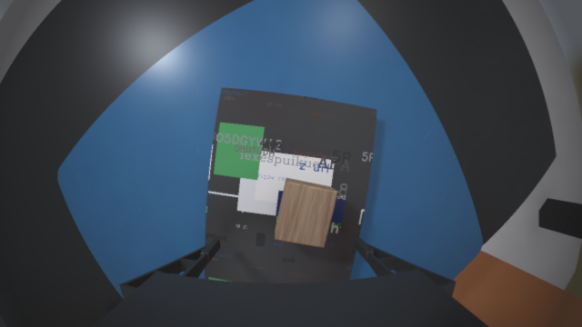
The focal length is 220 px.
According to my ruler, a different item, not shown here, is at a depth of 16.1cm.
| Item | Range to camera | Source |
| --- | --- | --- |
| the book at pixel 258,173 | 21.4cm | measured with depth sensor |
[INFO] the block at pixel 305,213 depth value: 18.2cm
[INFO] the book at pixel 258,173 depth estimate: 21.4cm
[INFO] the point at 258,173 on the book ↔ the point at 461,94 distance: 28.6cm
